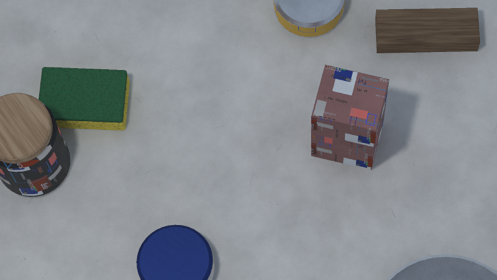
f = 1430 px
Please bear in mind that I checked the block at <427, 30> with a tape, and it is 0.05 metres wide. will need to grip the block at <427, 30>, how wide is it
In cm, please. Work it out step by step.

Physical size ≈ 5.0 cm (given)
No estimate is needed, so the answer is 5.0 cm.
